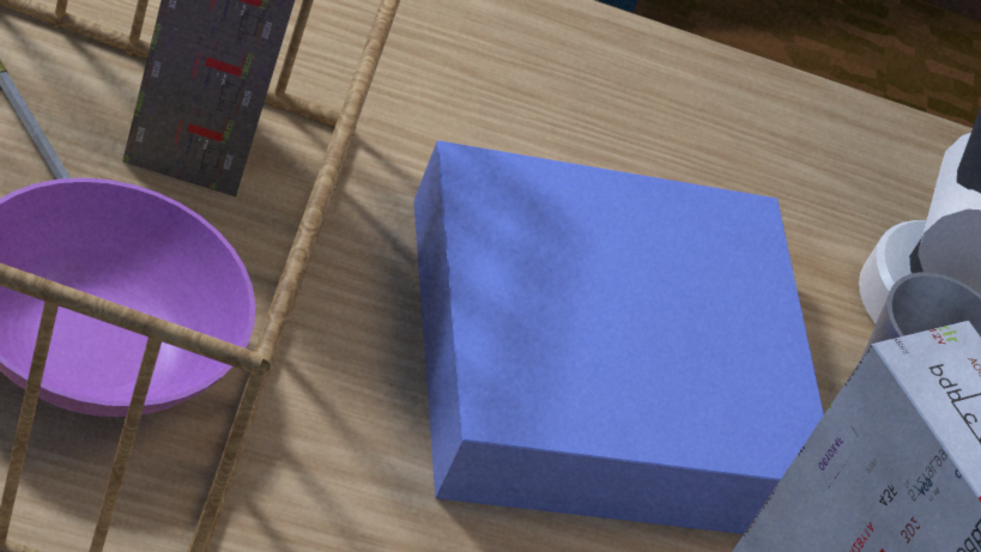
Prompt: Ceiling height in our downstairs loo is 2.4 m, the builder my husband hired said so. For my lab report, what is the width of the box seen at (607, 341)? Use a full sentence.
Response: The span of the box seen at (607, 341) from edge to edge is 0.23 m.

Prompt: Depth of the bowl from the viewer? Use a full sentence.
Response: The bowl is at a depth of 1.2 m.

